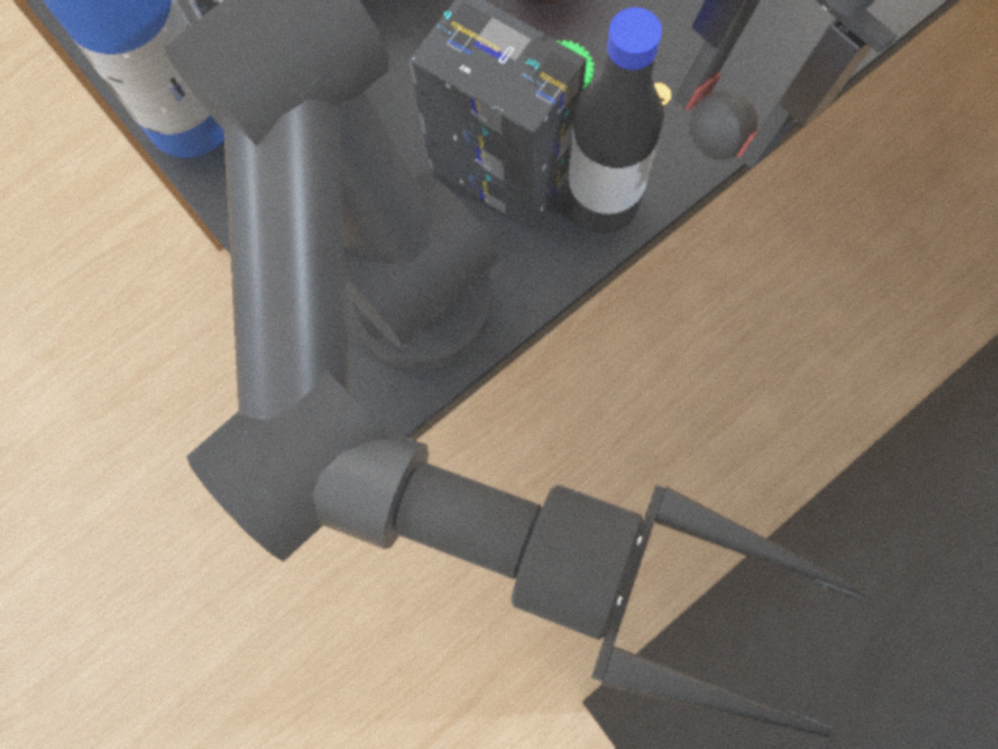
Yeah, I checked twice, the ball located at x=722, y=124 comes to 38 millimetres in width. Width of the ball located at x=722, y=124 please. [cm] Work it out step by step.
Actual size = 3.8 cm (your figure)
Answer: 3.8 cm
